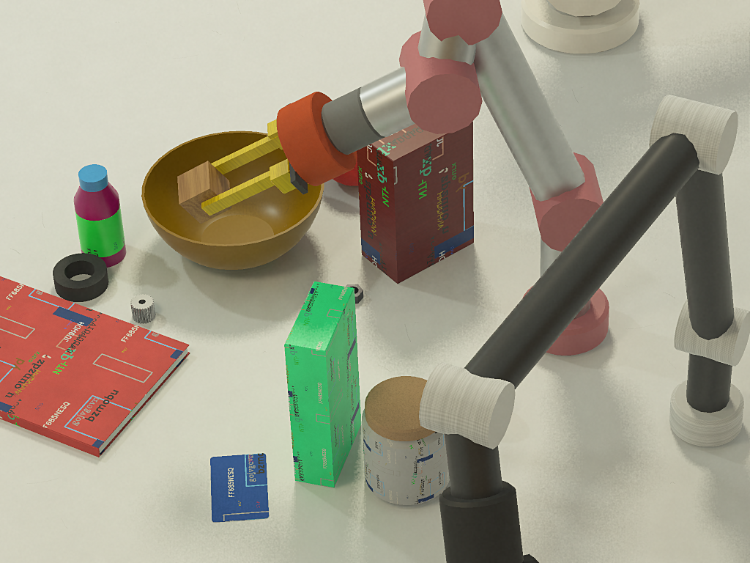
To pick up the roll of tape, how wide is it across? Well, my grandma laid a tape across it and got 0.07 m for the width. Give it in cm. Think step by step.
Real size = 7.0 cm (given)
There's nothing to calculate: the width is 7.0 cm.
